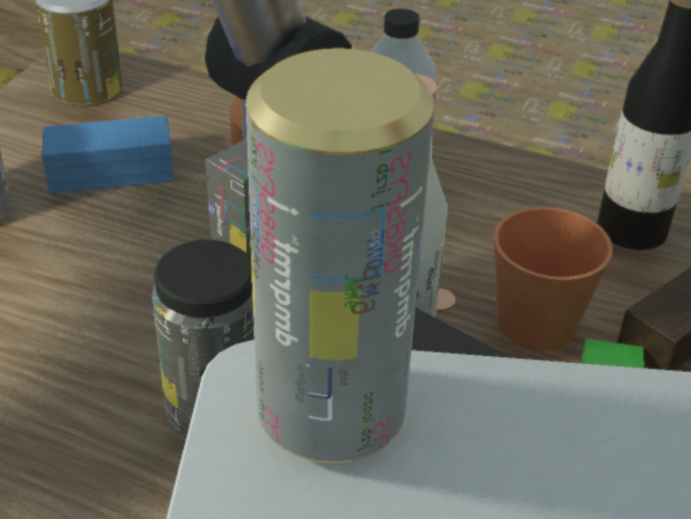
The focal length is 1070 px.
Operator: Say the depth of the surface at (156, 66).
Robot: I'd estimate 1146 mm.
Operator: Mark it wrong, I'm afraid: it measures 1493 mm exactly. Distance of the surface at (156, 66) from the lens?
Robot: The depth is 1493 mm.
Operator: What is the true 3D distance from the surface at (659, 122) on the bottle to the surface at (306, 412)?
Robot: It comes to 753 mm.
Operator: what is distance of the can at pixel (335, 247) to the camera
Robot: The camera is 394 mm from the can at pixel (335, 247).
